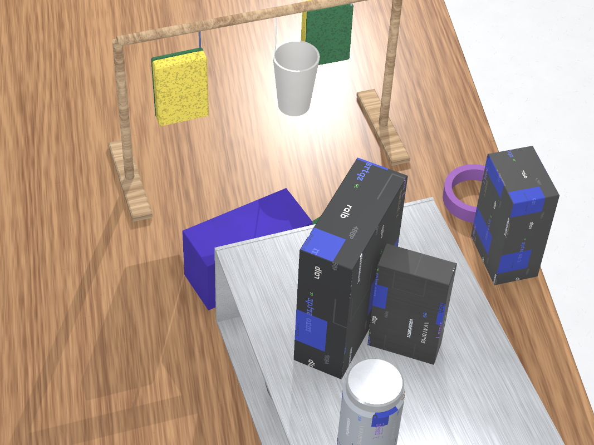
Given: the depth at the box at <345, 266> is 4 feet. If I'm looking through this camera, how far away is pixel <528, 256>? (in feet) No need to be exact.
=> 5 feet
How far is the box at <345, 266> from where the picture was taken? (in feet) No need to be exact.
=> 4 feet
